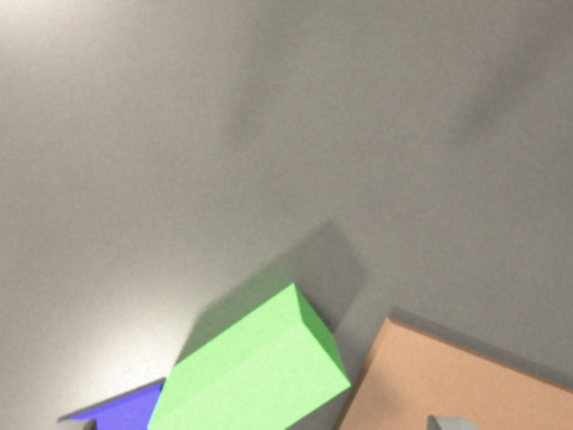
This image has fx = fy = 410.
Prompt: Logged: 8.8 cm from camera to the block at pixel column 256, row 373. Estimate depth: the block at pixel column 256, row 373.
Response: 8.8 cm.

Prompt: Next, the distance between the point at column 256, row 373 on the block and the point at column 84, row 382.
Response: 5.7 cm.

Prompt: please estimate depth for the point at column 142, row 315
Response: 10.9 cm.

